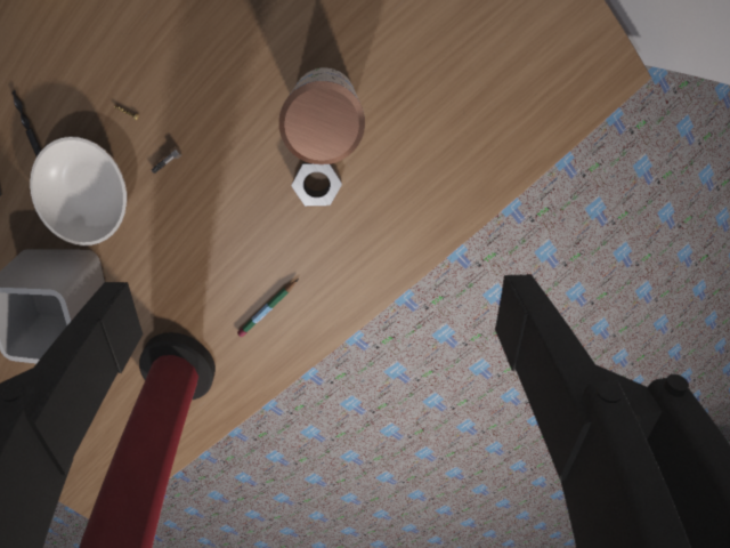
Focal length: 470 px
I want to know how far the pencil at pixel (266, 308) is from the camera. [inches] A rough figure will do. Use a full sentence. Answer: In camera coordinates, the pencil at pixel (266, 308) has a depth of 19in.
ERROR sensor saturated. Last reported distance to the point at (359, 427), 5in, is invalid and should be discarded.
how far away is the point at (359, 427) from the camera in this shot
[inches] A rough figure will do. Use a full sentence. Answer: The point at (359, 427) sits 65in from the camera.
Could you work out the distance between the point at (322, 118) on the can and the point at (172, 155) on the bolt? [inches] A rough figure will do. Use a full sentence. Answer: The straight-line distance between the point at (322, 118) on the can and the point at (172, 155) on the bolt is 8in.
